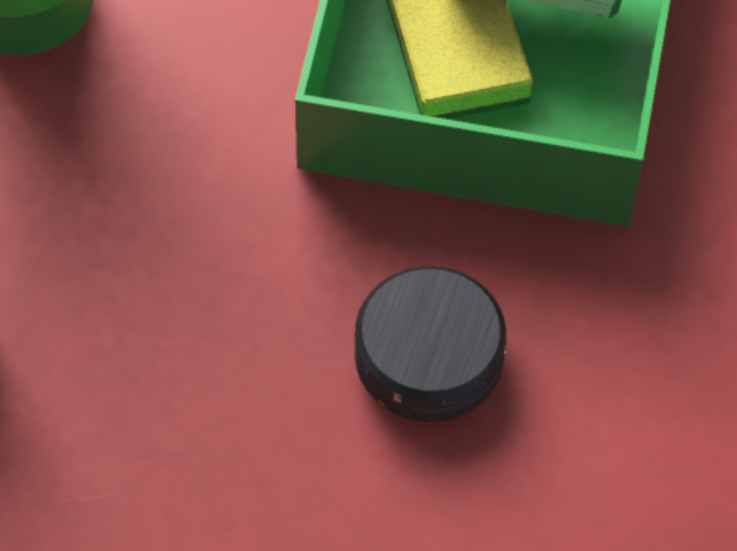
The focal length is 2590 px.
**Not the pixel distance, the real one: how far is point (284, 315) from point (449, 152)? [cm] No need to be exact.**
Approximately 13 centimeters

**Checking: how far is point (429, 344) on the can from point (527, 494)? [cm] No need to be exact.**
Approximately 10 centimeters

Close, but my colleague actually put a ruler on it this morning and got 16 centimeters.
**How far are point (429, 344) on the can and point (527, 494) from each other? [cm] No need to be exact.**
16 centimeters

